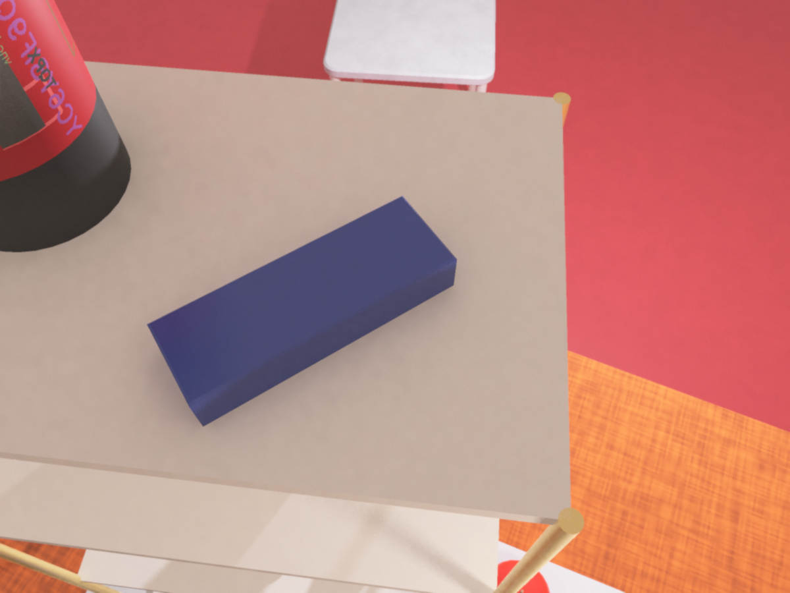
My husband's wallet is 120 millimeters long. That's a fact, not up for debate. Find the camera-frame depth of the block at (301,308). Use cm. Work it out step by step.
Actual span ≈ 10.5 cm
Edges: (173, 376), (439, 239)
Span in the image = √((439 - 173)² + (376 - 239)²) = 299 px
Focal length ≈ 650 px
Depth = focal length × actual span / span in the image = 650 × 10.5 / 299 = 22.8 cm
